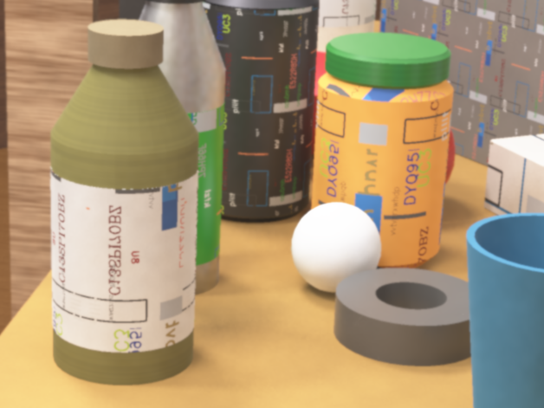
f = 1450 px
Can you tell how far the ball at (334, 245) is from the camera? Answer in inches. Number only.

26.6

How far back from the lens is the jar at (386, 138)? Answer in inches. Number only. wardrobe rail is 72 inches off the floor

27.5

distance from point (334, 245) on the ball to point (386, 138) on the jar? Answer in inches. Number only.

2.4

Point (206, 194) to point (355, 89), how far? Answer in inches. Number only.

3.5

